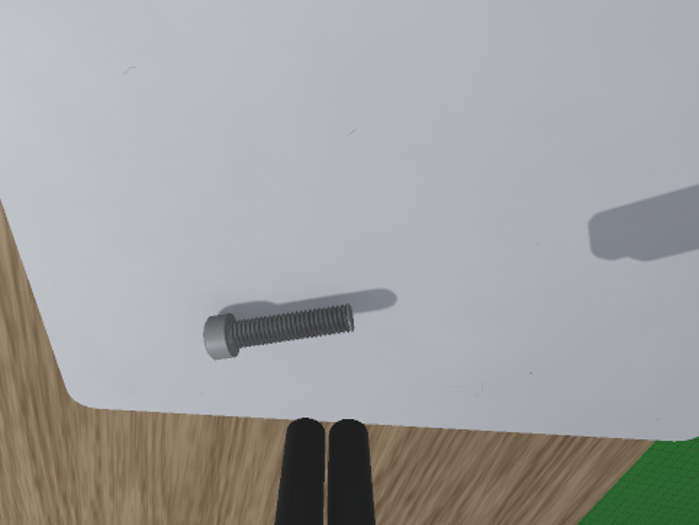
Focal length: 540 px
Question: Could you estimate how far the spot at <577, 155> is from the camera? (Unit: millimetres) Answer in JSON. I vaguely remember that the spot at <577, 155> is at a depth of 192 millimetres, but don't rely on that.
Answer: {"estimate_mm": 189}

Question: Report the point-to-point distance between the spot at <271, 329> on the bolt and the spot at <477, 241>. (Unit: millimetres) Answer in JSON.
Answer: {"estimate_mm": 89}

